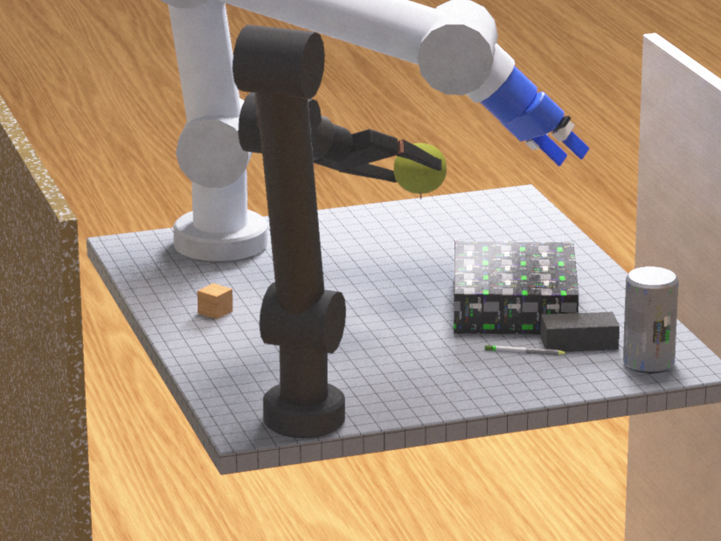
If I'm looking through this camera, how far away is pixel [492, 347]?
3.5 metres
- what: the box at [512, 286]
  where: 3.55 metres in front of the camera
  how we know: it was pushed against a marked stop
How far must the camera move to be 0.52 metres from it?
3.03 metres
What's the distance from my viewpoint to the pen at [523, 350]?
3.49 metres
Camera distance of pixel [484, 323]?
3.54 metres
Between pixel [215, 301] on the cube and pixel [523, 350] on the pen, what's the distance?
0.42 metres
